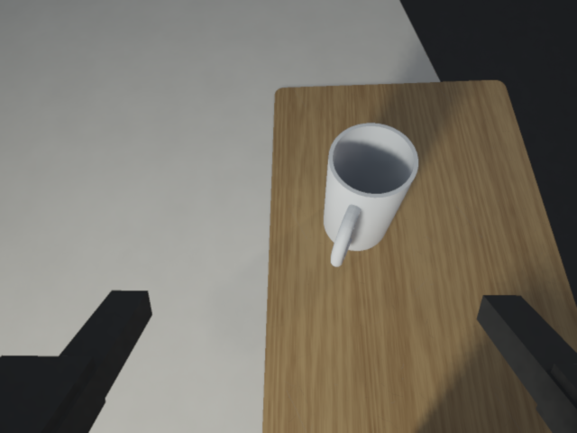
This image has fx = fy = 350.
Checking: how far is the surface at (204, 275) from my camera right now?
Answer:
34.9 cm
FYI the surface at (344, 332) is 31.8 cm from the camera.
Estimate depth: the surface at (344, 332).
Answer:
31.8 cm
